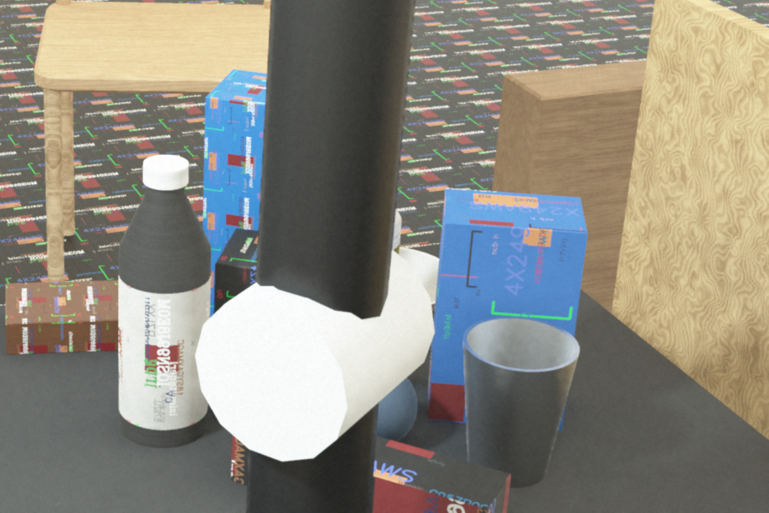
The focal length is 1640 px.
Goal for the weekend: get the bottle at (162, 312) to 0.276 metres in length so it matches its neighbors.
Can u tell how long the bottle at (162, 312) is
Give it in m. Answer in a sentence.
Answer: Along its longest axis, the bottle at (162, 312) measures 0.208 metres.
